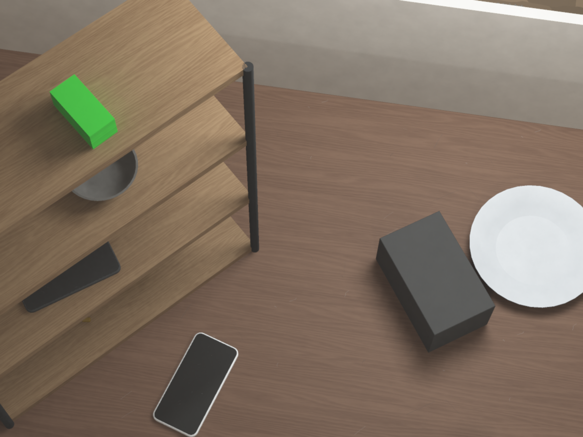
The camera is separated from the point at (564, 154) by 2.25 m.
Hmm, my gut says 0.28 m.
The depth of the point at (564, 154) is 2.25 m.
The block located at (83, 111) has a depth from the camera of 1.55 m.
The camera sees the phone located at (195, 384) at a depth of 2.07 m.
